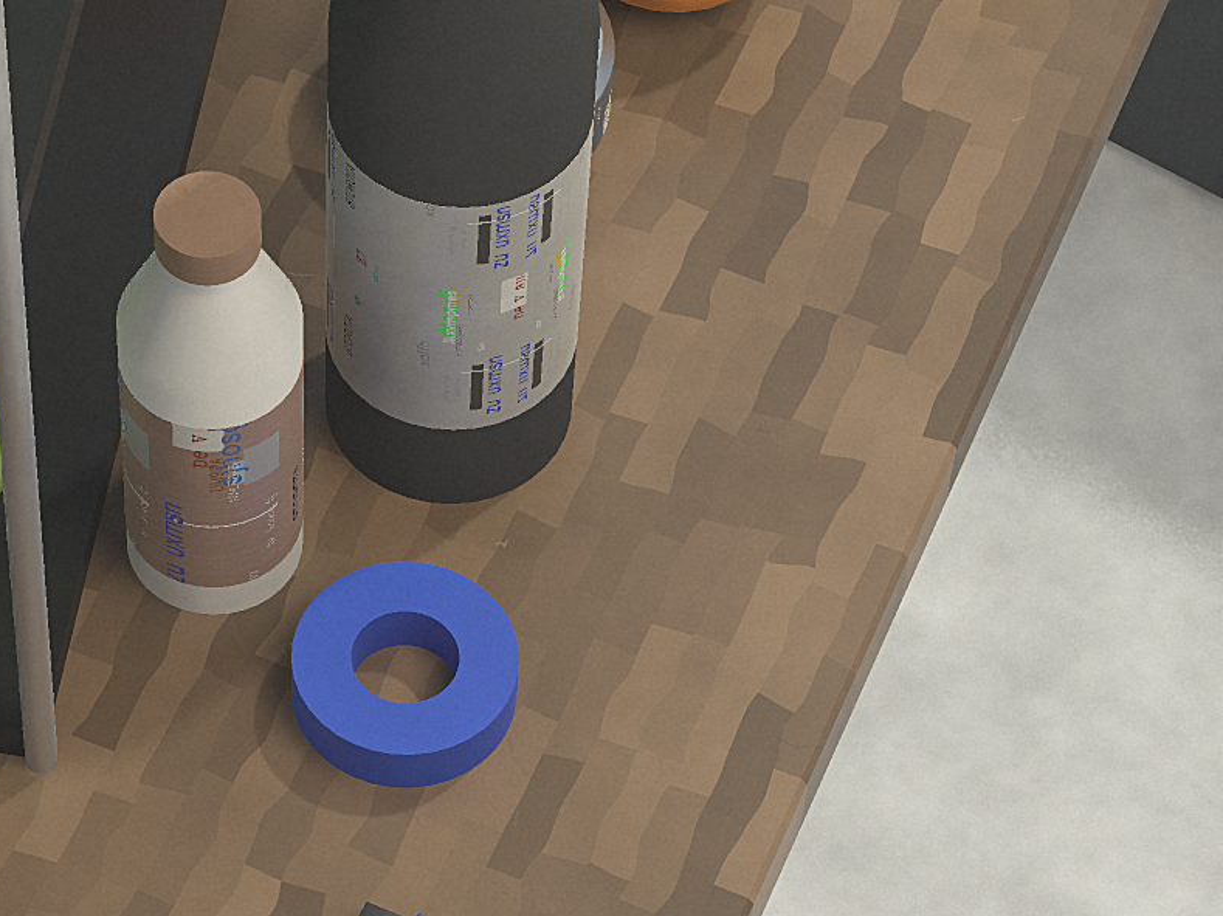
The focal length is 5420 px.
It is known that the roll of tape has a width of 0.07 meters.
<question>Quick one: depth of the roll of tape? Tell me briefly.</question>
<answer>The camera is 1.67 meters from the roll of tape.</answer>
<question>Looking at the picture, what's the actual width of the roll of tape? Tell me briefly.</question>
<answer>0.07 meters wide.</answer>
